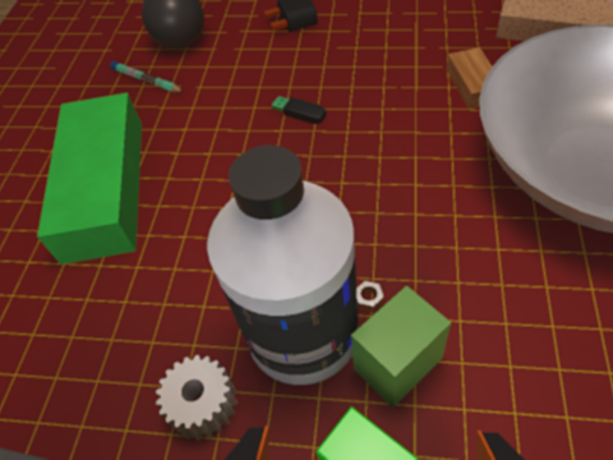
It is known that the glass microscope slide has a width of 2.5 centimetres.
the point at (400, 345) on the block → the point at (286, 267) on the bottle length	8.4 centimetres.
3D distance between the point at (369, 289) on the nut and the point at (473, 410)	9.4 centimetres.
